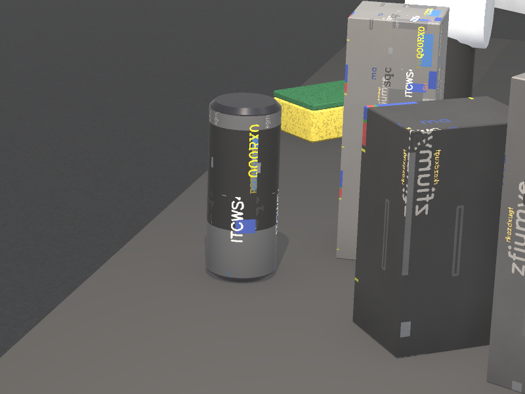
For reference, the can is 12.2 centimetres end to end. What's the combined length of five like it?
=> 61 centimetres.
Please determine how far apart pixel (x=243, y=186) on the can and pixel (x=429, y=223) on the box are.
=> 15.2 centimetres.
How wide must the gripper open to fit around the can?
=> 4.6 centimetres.
